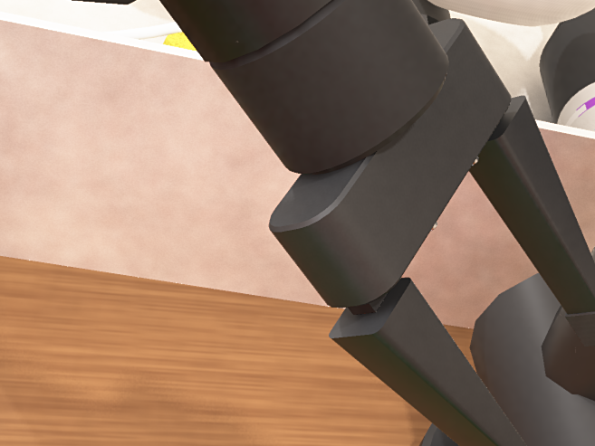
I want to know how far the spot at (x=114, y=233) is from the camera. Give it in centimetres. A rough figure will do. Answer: 78 cm.
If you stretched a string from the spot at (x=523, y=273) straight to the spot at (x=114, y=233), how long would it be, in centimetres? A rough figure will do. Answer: 25 cm.
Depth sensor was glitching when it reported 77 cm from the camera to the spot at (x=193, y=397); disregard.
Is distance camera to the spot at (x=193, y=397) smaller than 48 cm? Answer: No.
